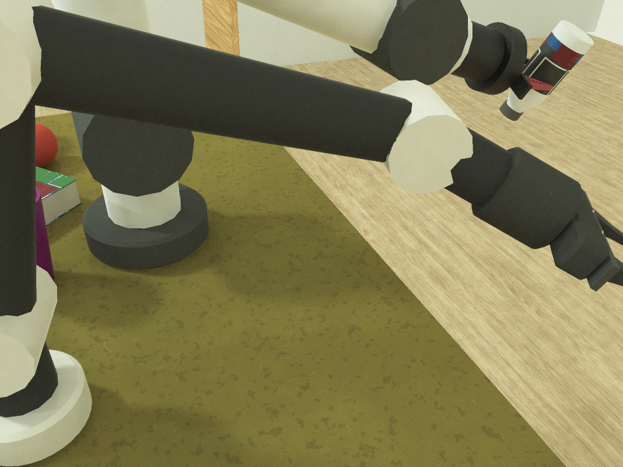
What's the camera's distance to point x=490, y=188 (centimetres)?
around 41.5 cm

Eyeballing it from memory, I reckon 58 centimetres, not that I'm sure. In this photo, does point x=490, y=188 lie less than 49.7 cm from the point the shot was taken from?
yes

